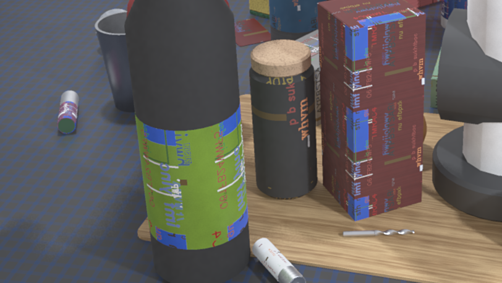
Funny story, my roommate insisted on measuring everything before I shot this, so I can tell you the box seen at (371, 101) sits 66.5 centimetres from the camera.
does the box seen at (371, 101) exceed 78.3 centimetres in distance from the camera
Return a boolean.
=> False
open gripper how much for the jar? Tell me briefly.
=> 4.7 centimetres wide.
